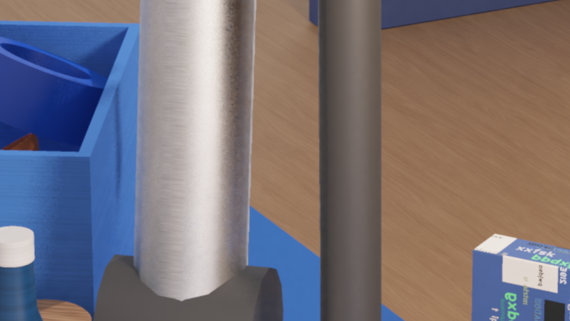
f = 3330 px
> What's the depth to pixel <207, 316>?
Pixel <207, 316> sits about 2.24 m away.
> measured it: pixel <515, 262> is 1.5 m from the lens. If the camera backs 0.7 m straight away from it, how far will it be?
It works out to 2.2 m.
